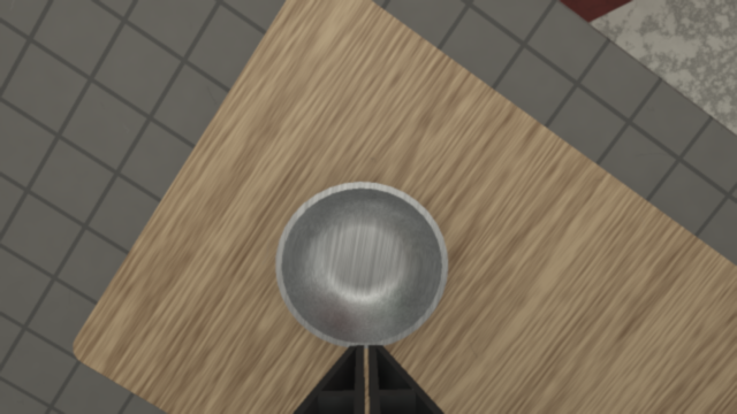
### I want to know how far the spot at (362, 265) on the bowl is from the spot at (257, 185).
Approximately 71 millimetres.

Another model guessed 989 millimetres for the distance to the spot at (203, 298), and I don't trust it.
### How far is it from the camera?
Approximately 254 millimetres.

